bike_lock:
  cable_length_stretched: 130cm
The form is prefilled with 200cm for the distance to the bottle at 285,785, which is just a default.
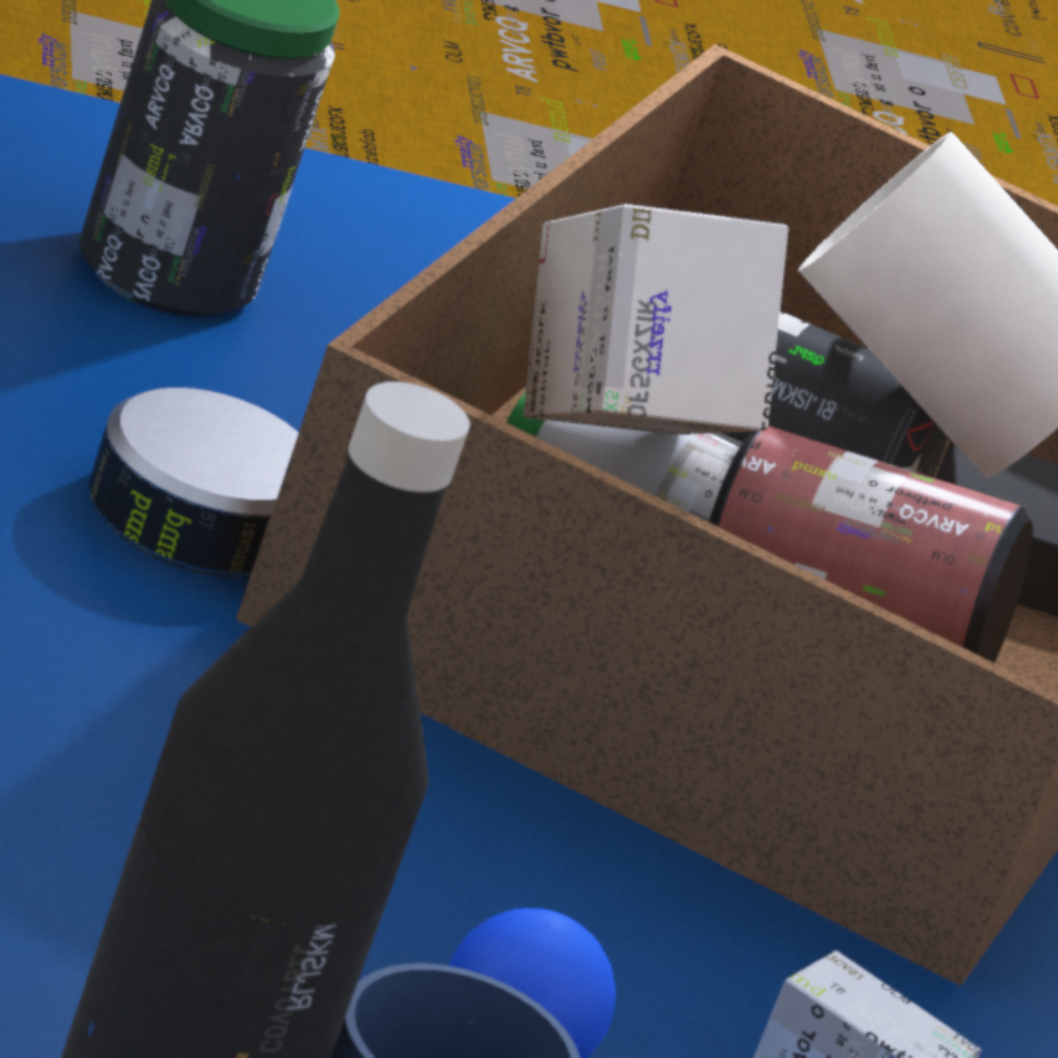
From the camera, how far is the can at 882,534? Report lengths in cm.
189

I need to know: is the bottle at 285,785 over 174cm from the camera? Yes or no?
No.

